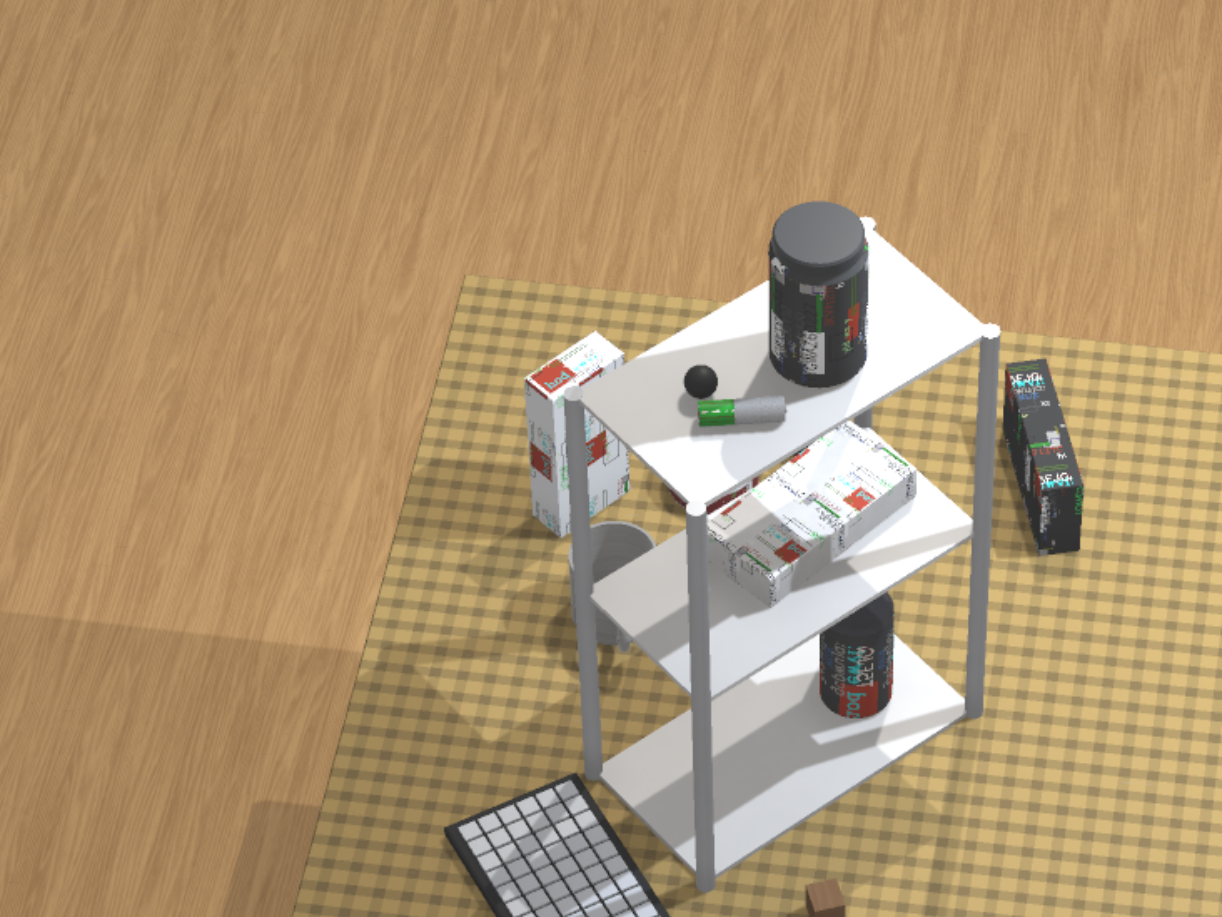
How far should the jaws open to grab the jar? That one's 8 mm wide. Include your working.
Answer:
8 mm can't be right, so I'll go by the picture.
Distance ~ 372.7 cm
Endpoints: (768, 293), (867, 293)
Size in pixels = 867 - 768 = 99 px
Focal length ~ 4670 px
Actual size = distance * size in pixels / focal length = 372.7 * 99 / 4670 = 7.9 cm
